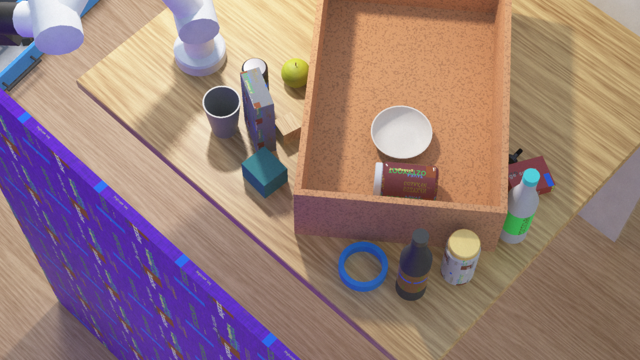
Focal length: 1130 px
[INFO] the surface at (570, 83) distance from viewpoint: 2.44 meters.
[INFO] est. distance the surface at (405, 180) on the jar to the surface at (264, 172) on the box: 0.28 meters.
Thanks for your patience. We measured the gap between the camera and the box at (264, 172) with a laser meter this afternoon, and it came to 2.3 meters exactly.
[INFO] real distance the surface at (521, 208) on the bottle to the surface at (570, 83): 0.44 meters.
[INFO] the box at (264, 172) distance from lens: 2.3 meters.
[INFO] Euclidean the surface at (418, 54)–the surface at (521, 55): 0.23 meters.
